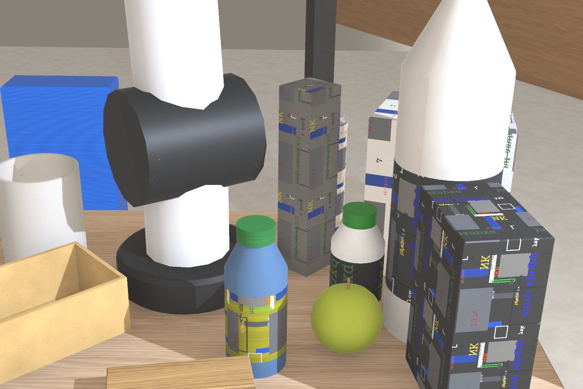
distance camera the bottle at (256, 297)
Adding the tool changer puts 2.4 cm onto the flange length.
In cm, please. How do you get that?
Physical span ≈ 13.1 cm
Edge pixels: (255, 215), (255, 378)
Span in the image = 378 - 215 = 163 px
Focal length ≈ 780 px
Depth = focal length · physical span / span in the image = 780 · 13.1 / 163 = 62.7 cm
